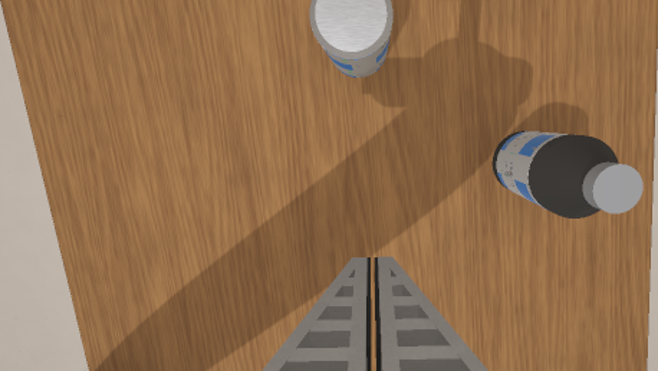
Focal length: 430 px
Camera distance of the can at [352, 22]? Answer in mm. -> The can at [352, 22] sits about 274 millimetres away.
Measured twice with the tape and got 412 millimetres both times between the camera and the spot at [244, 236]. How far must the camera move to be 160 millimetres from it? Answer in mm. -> That would be 252 millimetres.
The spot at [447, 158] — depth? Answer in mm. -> 381 millimetres from the camera.
